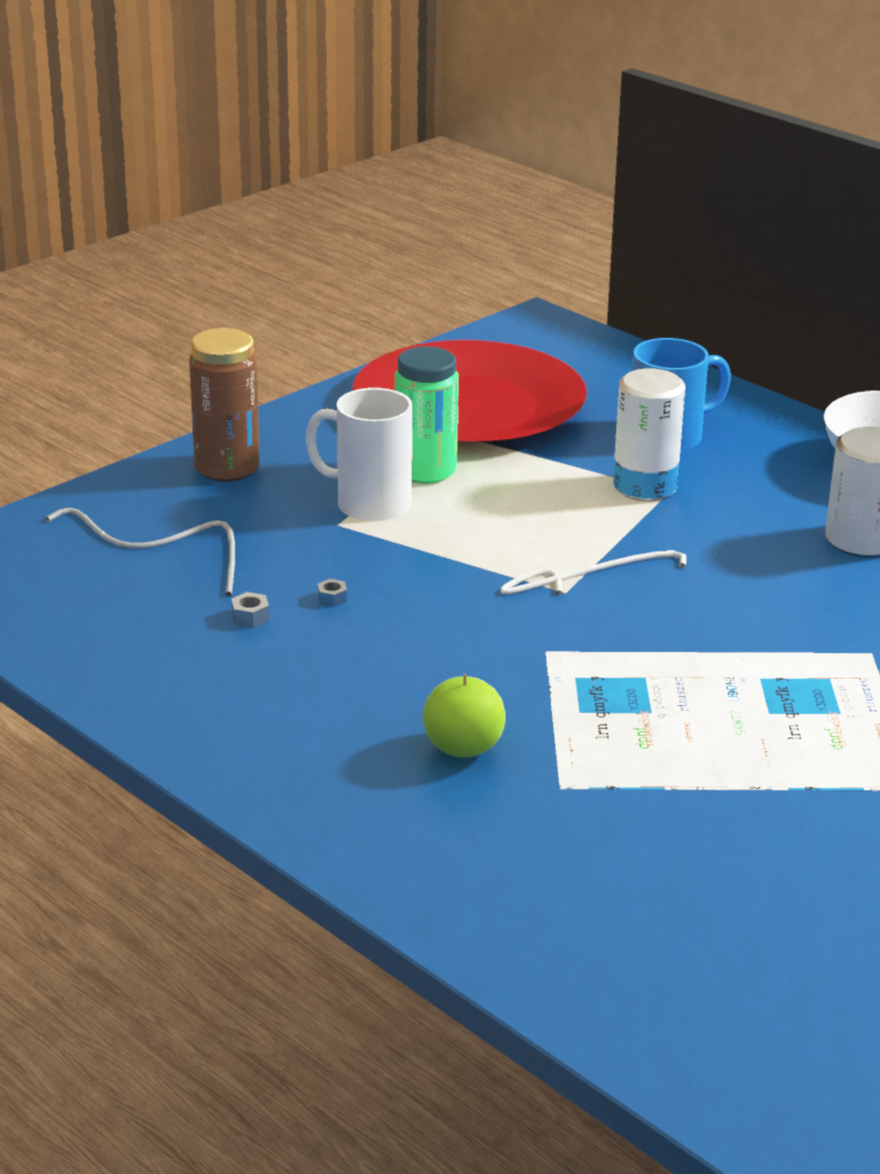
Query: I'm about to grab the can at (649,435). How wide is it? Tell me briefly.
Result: 0.06 meters
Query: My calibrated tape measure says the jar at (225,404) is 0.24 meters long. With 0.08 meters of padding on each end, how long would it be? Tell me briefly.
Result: Going by the figure you gave, it's 0.4 meters.
